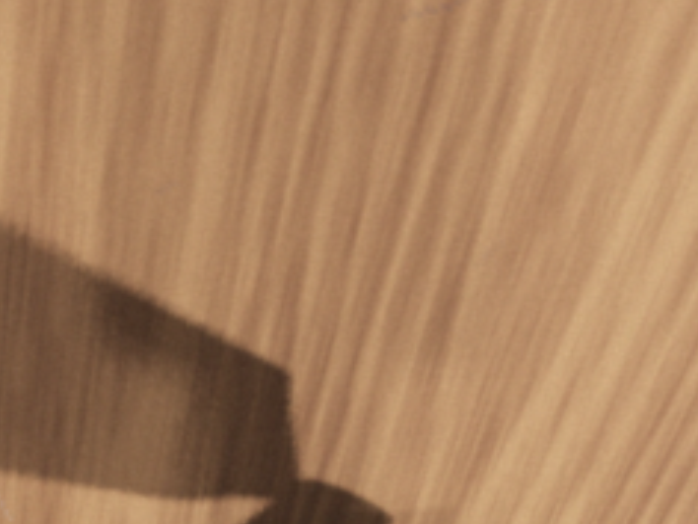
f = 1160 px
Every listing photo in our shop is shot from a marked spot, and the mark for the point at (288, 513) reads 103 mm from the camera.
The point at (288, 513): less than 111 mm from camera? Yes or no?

Yes

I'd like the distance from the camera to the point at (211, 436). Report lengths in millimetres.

Seen from the camera, the point at (211, 436) lies at a depth of 98 mm.

